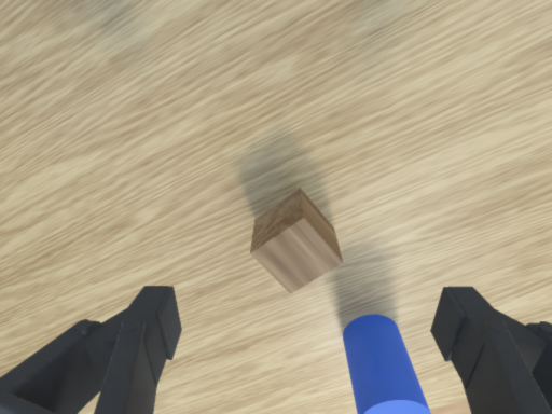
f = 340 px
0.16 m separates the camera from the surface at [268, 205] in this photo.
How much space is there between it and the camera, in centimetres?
16 cm

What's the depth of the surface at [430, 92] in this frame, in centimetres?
approx. 13.5 cm

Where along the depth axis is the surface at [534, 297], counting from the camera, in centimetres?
approx. 18.4 cm

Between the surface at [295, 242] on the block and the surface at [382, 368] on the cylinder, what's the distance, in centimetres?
approx. 8 cm

